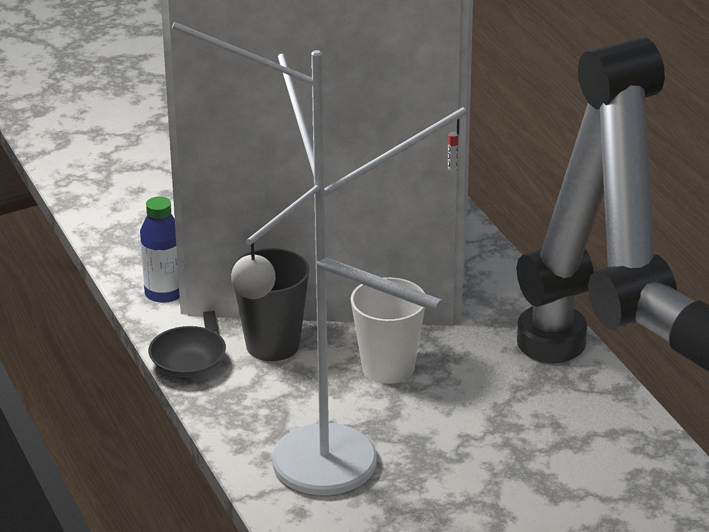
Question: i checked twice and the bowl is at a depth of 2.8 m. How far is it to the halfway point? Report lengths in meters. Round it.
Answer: 1.4 m

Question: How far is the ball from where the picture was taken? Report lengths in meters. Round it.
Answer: 2.2 m

